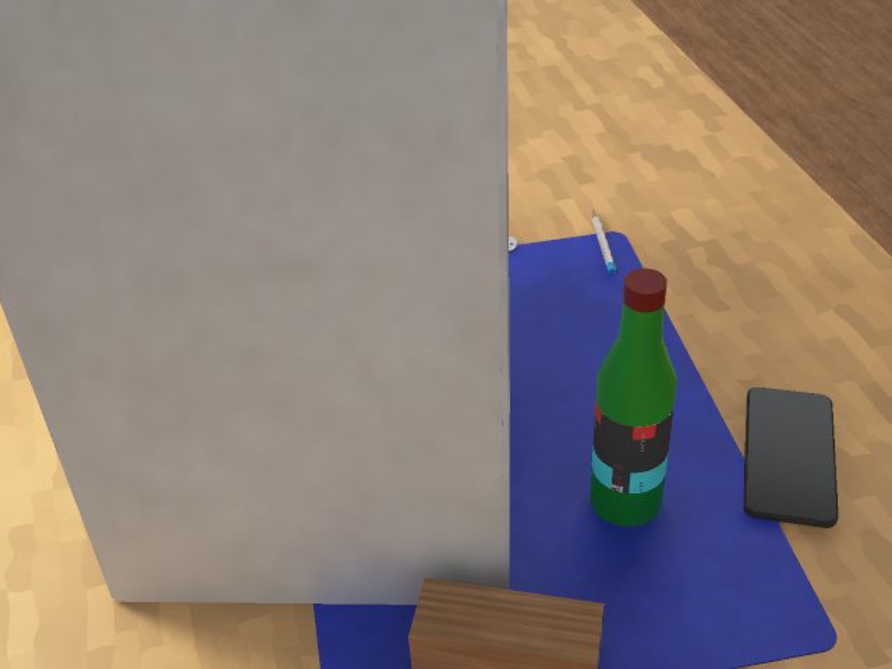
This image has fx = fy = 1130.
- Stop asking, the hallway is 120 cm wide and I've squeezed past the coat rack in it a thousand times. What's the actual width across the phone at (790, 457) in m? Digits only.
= 0.076
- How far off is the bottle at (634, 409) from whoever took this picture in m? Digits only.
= 0.847
